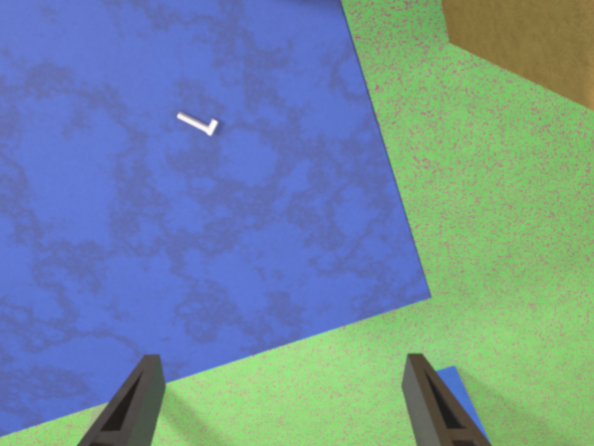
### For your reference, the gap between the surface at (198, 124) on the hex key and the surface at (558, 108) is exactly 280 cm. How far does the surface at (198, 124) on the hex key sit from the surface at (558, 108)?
280 cm

